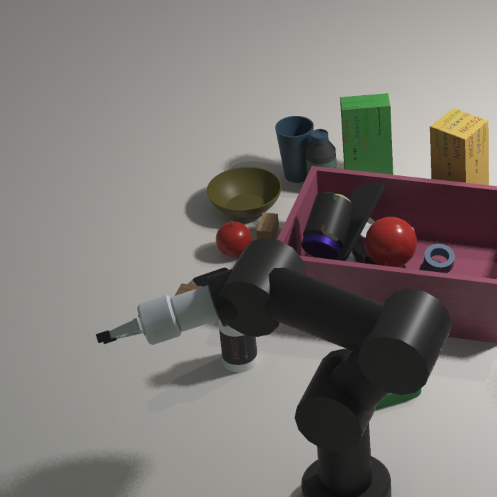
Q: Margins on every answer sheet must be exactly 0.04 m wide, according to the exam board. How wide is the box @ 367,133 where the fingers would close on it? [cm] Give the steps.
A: Depth ≈ 362.6 cm
Edge pixels: (342, 136), (391, 133)
Span in pixels = √((391 − 342)² + (136 − 133)²) = 49 px
Focal length ≈ 2090 px
Real span = depth × span in pixels ÷ focal length = 362.6 × 49 ÷ 2090 = 8.5 cm
